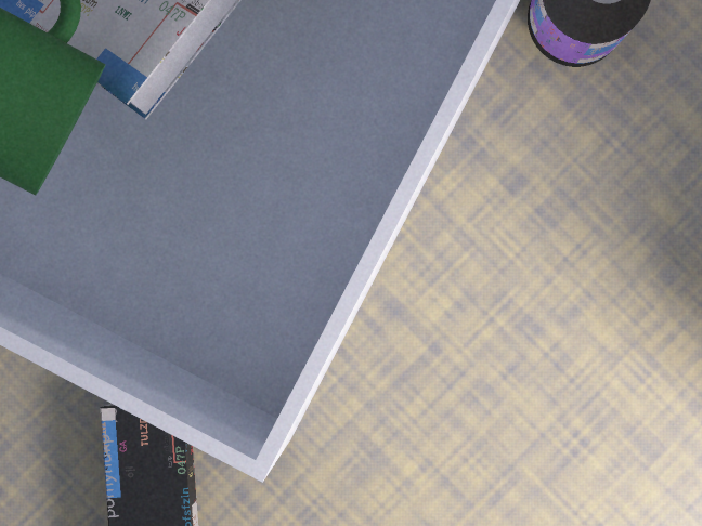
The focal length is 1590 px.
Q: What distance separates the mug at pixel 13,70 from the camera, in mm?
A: 719mm
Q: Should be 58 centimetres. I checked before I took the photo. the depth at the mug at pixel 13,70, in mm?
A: 580mm
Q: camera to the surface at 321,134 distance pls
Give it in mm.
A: 740mm
